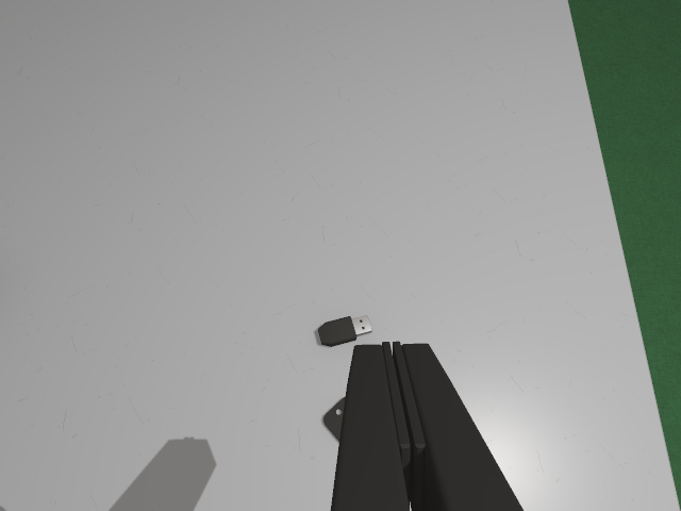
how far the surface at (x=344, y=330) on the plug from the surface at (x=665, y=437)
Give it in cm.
113.1
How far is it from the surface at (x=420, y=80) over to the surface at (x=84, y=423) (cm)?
39.4
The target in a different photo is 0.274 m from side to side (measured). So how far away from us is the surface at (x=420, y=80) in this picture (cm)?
44.1
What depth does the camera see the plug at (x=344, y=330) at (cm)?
31.8
